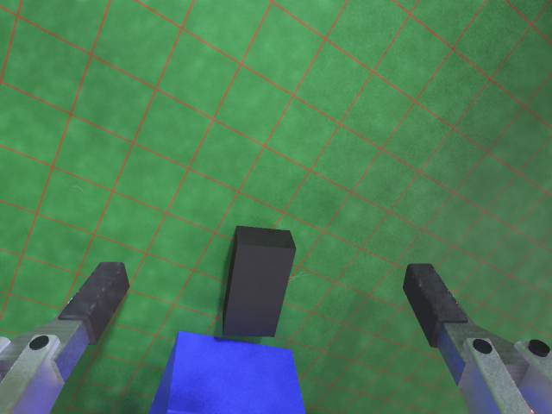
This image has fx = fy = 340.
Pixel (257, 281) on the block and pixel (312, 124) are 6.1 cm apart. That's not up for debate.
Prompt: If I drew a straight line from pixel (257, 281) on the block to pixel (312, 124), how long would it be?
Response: 6.1 cm

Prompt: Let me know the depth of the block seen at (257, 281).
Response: ~13 cm

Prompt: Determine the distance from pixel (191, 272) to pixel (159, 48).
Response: ~8.3 cm

